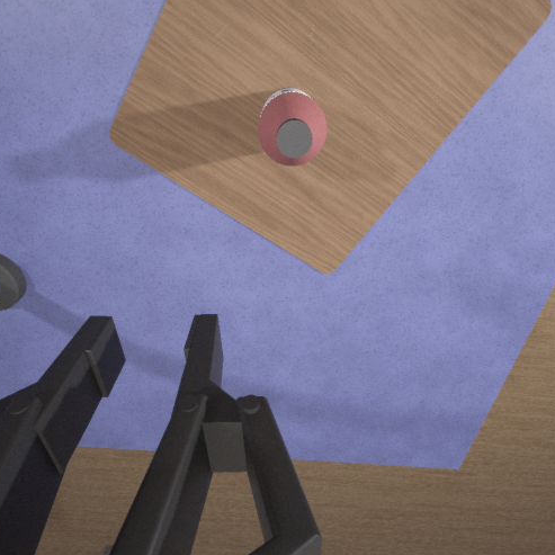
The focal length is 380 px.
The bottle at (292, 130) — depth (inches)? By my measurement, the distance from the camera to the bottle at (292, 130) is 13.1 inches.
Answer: 13.1 inches
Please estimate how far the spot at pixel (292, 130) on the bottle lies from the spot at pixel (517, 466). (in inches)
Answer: approximately 111.7 inches
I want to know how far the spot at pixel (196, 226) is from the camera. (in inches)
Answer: approximately 22 inches
